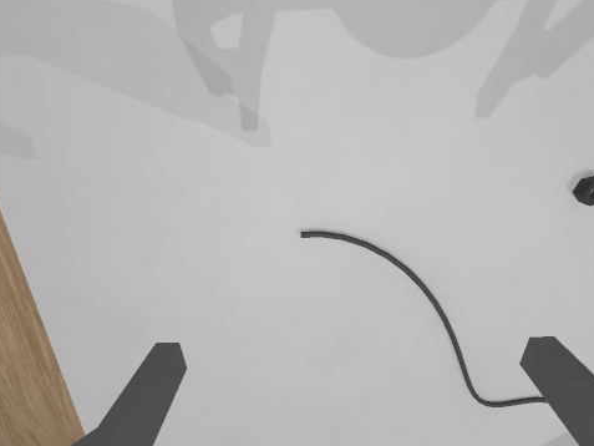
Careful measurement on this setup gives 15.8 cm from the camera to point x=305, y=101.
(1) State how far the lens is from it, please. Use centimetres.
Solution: 15.8 cm
